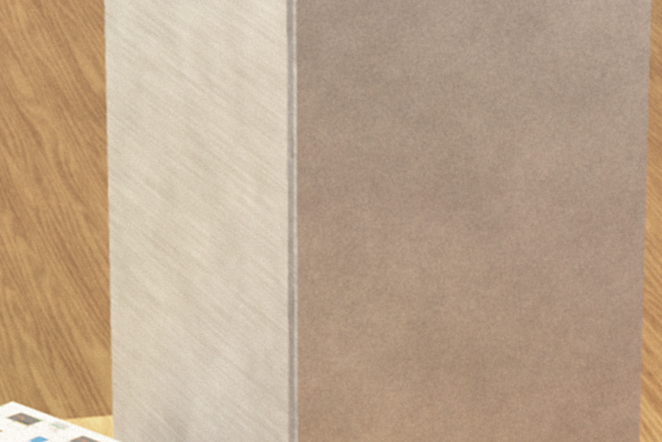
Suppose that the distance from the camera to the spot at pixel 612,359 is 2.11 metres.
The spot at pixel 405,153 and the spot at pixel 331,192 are 0.04 metres apart.
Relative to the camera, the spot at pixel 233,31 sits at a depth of 2.05 metres.
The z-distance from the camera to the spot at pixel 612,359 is 2.11 metres.
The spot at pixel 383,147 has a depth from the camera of 2.02 metres.
